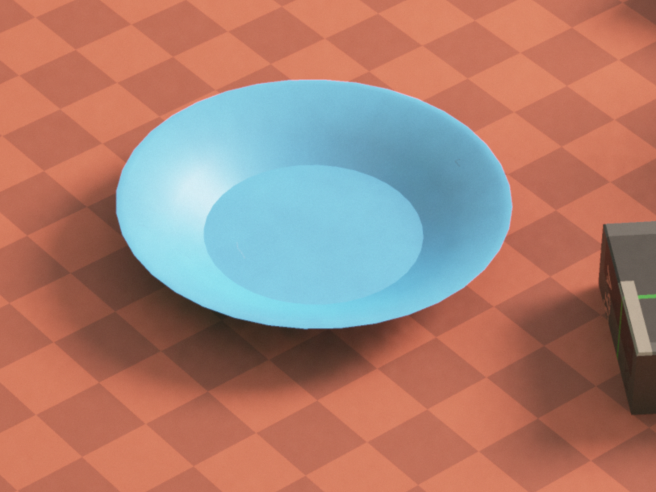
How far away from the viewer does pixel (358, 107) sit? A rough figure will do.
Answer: 1.4 m
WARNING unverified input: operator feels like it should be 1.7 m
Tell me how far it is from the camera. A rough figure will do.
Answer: 1.4 m
